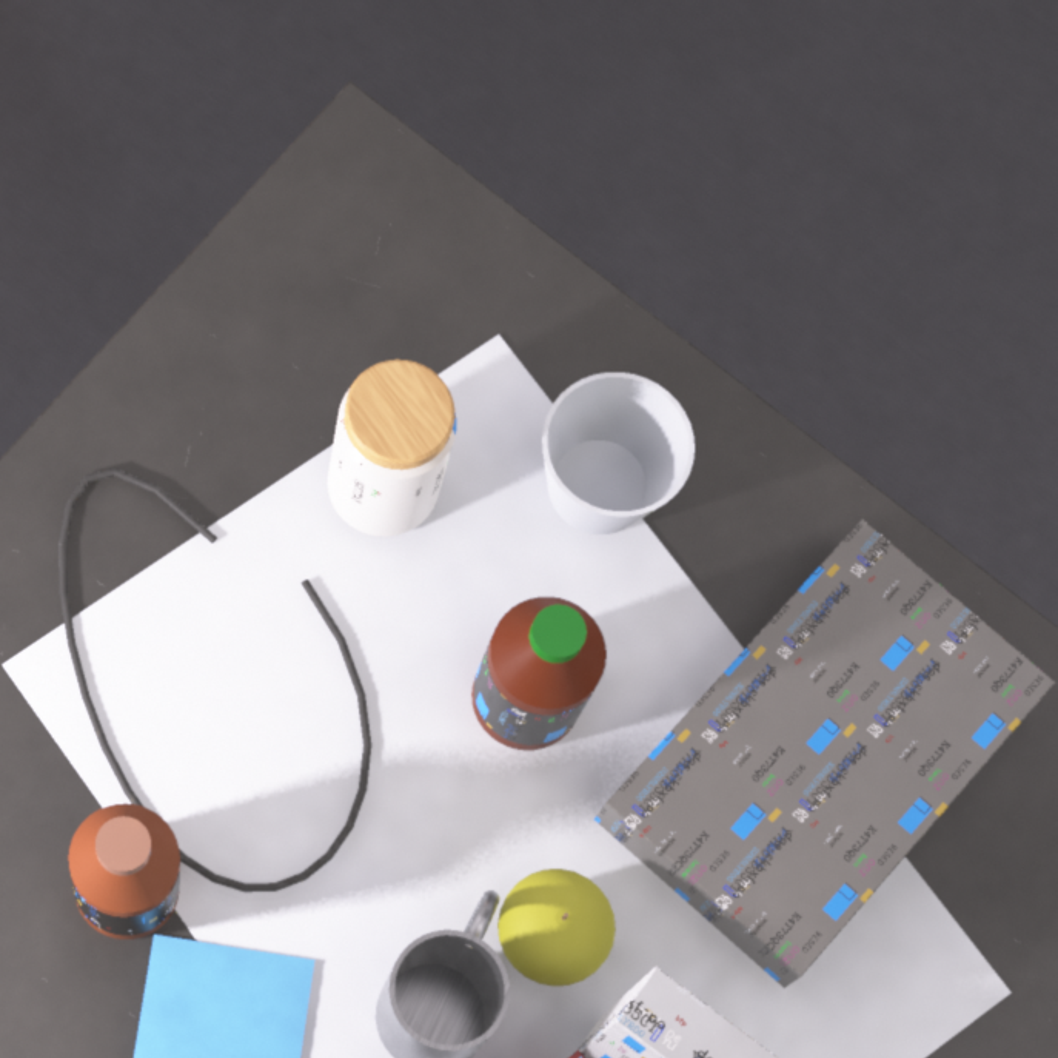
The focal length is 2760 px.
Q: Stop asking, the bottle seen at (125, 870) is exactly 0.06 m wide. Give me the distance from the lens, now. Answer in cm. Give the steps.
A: Real size = 6.0 cm (given)
Opposite edges: (71, 871), (179, 871)
Size in pixels = 179 − 71 = 108 px
Distance from the camera = focal length × real size / size in pixels = 2760 × 6.0 / 108 = 153.3 cm
